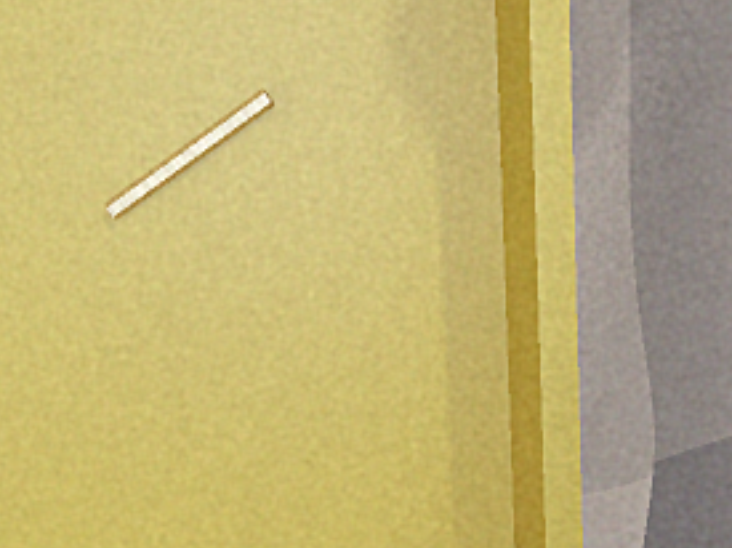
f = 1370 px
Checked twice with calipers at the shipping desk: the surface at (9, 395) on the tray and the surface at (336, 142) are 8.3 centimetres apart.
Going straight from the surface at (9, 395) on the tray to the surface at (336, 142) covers 8.3 centimetres.
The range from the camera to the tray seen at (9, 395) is 27.2 centimetres.
